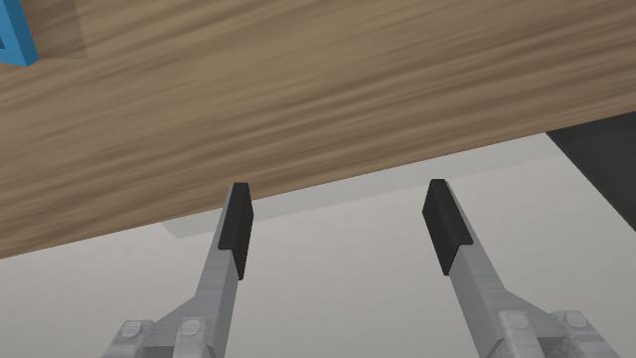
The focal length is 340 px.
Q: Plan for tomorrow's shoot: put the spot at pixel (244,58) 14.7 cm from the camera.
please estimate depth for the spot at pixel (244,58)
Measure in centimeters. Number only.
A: 18.8
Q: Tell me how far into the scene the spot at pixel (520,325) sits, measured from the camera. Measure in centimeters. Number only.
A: 8.7
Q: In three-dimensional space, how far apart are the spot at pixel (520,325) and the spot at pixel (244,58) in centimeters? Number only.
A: 17
